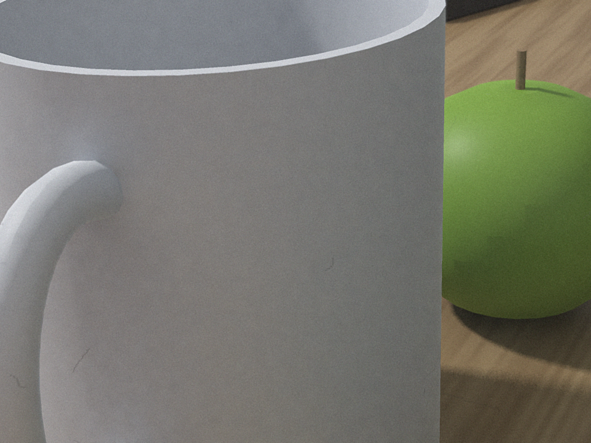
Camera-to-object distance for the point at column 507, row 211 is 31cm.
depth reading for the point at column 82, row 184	19.7cm
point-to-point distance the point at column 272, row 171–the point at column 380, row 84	2.7cm
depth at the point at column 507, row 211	31cm
